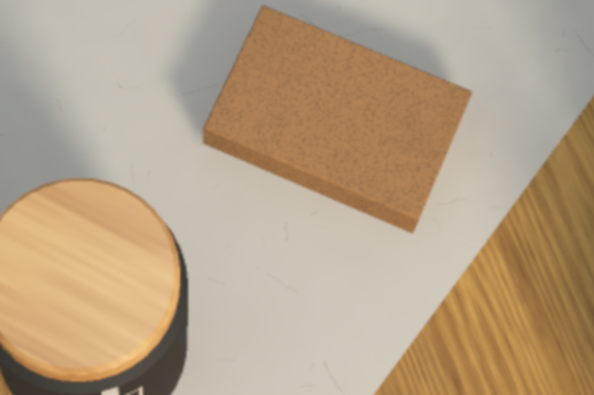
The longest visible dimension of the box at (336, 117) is 10 cm.
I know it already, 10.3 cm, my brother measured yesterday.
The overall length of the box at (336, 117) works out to 10.3 cm.
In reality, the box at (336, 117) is 7.1 cm wide.
